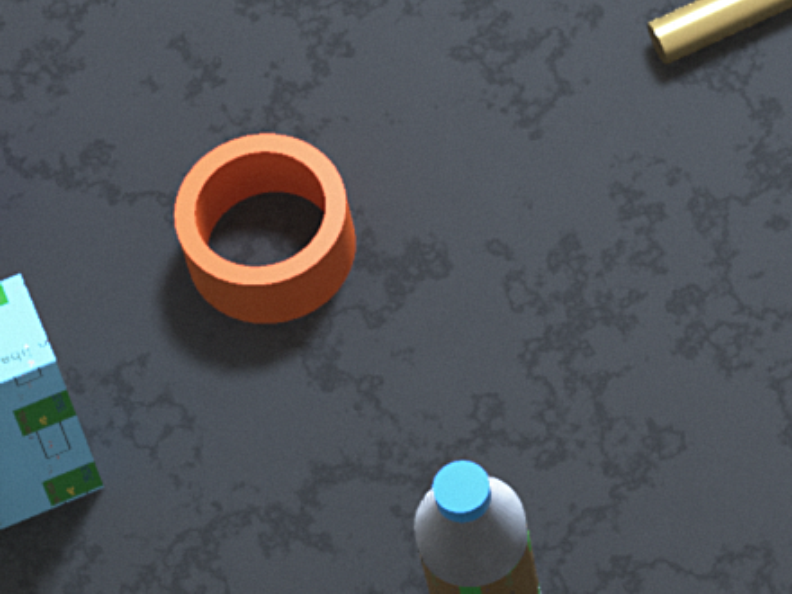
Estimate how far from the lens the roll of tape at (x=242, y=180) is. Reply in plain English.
The roll of tape at (x=242, y=180) is at a depth of 2.74 m.

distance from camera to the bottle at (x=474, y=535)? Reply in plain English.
The distance from the camera to the bottle at (x=474, y=535) is 2.5 m.

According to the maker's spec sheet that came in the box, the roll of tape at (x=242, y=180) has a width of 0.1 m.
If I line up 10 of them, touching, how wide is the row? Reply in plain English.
It works out to 1 m.

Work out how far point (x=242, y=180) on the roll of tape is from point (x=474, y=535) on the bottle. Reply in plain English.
Point (x=242, y=180) on the roll of tape and point (x=474, y=535) on the bottle are 0.35 m apart.

